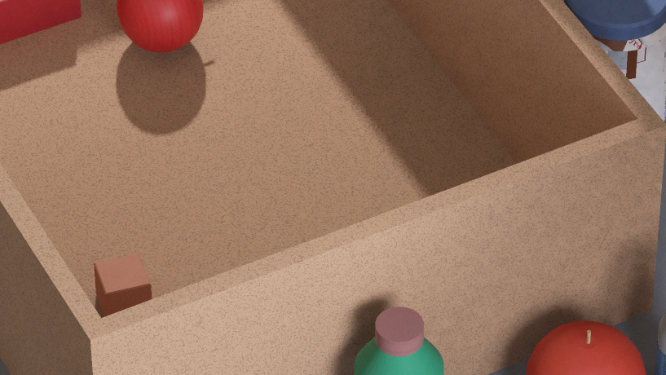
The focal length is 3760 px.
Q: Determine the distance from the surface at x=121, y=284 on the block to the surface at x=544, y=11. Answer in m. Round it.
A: 0.3 metres
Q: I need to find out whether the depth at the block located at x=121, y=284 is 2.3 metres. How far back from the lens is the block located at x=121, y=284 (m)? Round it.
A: 2.5 metres
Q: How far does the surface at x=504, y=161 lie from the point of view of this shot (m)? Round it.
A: 2.6 metres
